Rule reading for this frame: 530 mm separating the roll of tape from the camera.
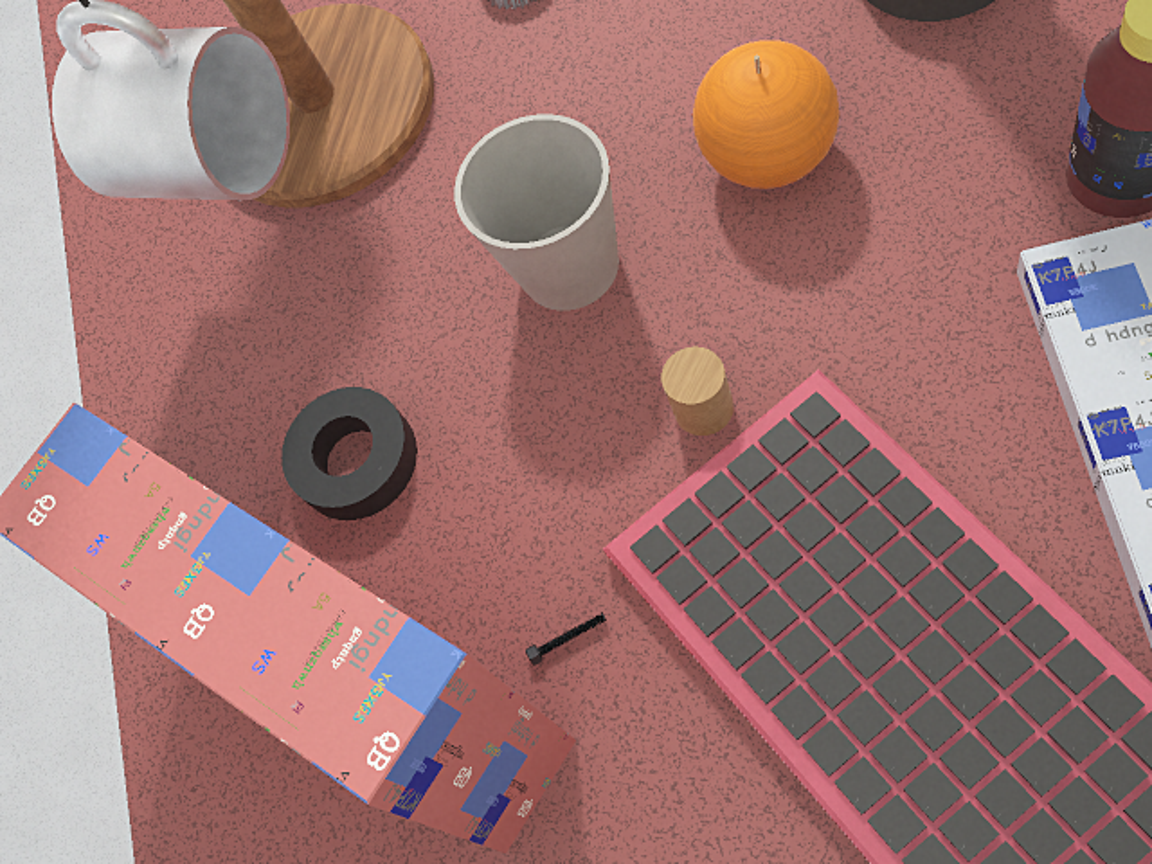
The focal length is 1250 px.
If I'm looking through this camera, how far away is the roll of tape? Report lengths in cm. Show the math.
Depth ≈ 53.0 cm (as stated)
No estimate is needed, so the answer is 53.0 cm.
